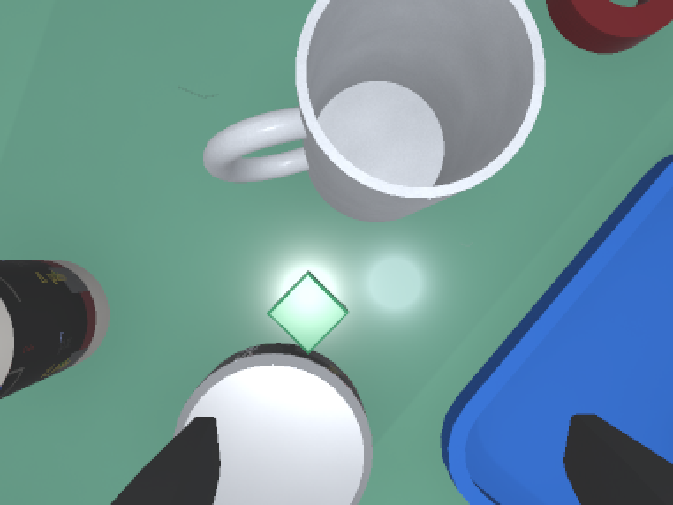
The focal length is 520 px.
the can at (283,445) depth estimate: 21.3 cm
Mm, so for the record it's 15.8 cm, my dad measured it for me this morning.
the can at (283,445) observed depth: 15.8 cm
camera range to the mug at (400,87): 18.3 cm
